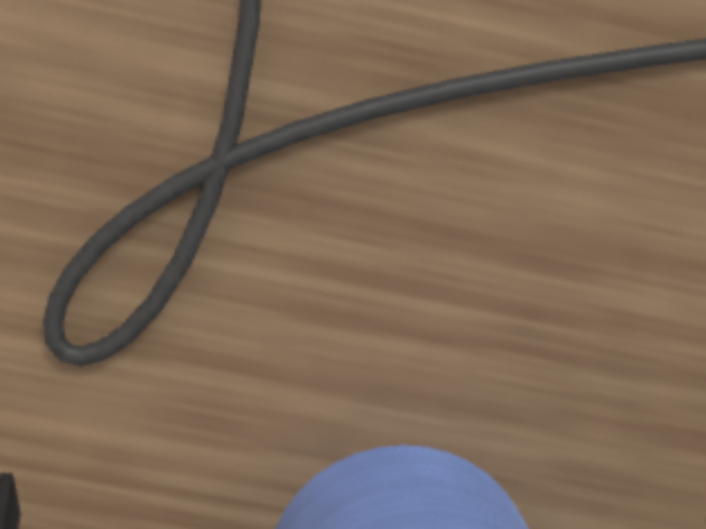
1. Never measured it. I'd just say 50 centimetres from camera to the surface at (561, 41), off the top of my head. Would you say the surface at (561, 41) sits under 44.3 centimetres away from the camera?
Yep.
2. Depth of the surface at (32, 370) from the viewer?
37.3 centimetres.
